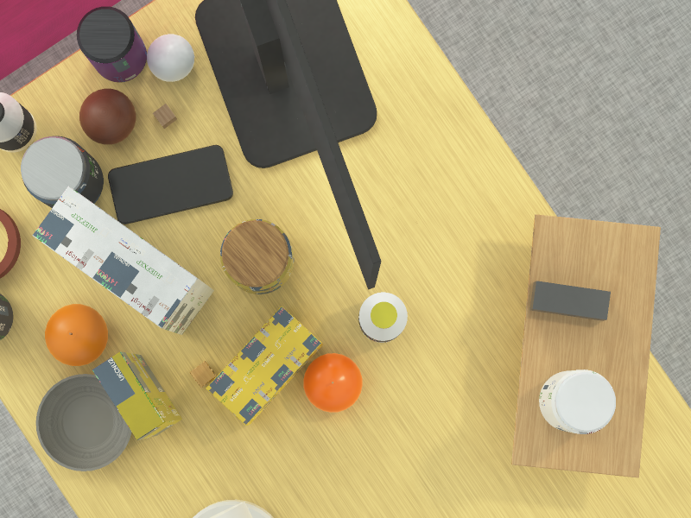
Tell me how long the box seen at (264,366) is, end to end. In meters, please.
0.13 meters
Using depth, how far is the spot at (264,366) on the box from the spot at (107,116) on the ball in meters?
0.35 meters
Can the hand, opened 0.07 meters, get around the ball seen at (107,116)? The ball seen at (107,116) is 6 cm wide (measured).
yes
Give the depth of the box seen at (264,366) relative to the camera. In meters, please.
1.71 meters
